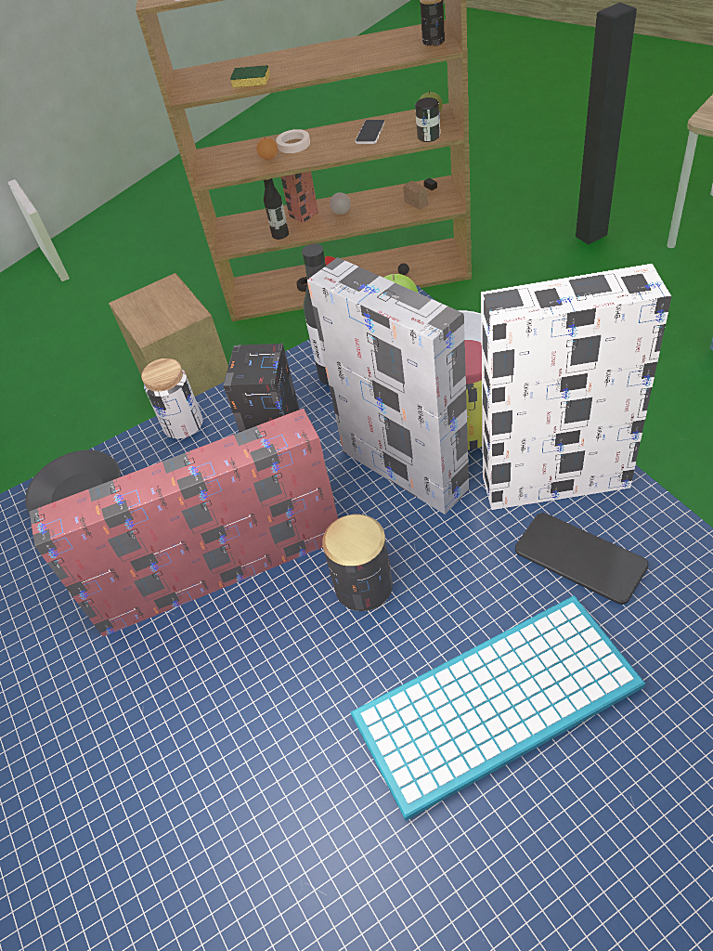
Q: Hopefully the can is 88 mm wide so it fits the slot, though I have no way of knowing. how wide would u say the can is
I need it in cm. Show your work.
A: Distance ~ 93.7 cm
Edges: (328, 570), (387, 555)
Span in pixels = sqrt((387 - 328)**2 + (570 - 555)**2) = 61 px
Focal length ~ 800 px
Real span = distance * span in pixels / focal length = 93.7 * 61 / 800 = 7.1 cm
